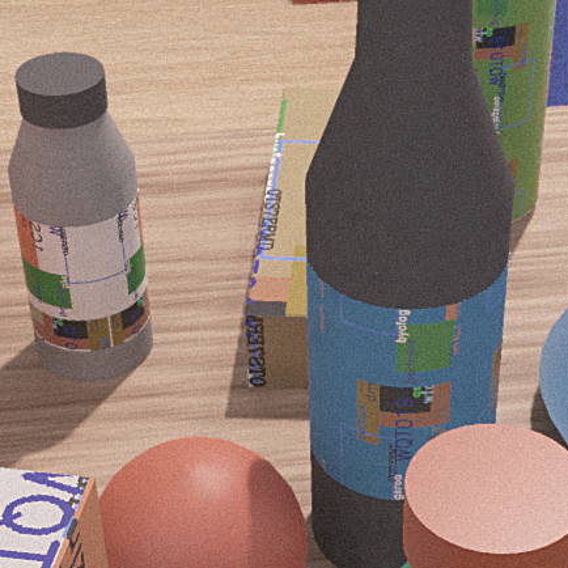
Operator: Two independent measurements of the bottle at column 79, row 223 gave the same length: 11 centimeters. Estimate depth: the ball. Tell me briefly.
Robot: 38.3 centimeters from the camera.
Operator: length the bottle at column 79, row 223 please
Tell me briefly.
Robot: Based on your figure, 11 centimeters.
